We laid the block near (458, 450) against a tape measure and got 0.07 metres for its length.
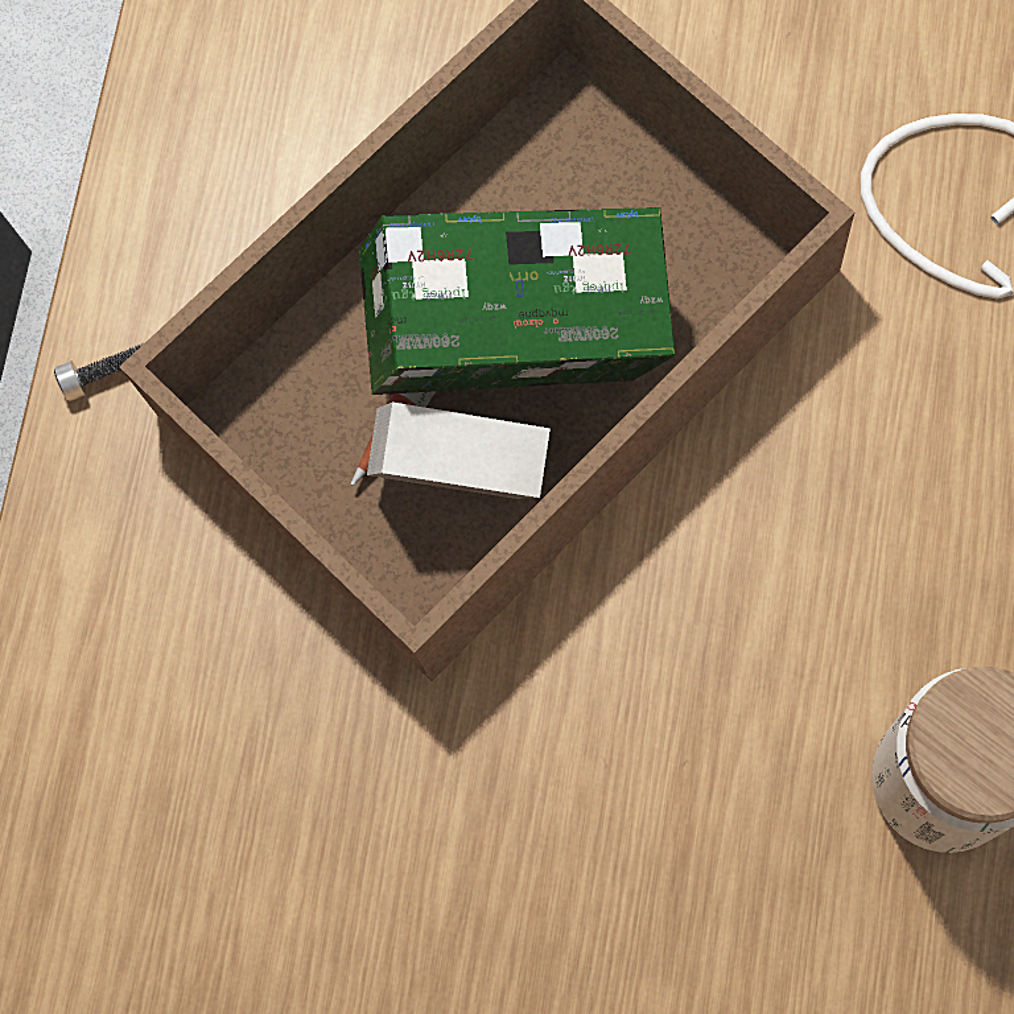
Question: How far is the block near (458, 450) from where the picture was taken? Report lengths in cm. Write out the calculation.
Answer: Physical size ≈ 7.0 cm, as given
Endpoints: (372, 437), (543, 464)
Size in pixels = √((543 − 372)² + (464 − 437)²) = 173 px
Focal length ≈ 1970 px
Depth = focal length × physical size ÷ size in pixels = 1970 × 7.0 ÷ 173 = 79.7 cm
